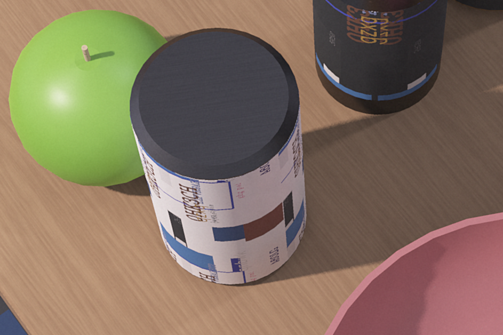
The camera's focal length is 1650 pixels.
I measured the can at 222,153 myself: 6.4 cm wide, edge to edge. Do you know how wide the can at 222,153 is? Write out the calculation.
True size: about 6.4 cm (from the question)
So the width is 6.4 cm.
